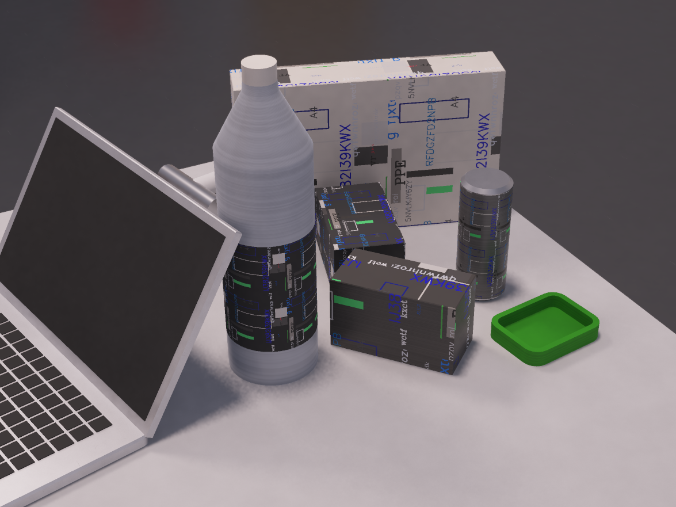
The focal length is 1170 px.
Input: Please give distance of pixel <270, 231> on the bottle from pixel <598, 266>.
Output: 164 cm.
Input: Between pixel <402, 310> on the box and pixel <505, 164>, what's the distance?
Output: 189 cm.
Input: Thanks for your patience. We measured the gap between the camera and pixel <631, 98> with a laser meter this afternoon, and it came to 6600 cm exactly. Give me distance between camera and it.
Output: About 326 cm, going by the photo. Is 6600 cm a typo?
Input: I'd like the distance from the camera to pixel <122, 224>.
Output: 111 cm.
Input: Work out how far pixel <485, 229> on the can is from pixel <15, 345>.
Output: 48 cm.
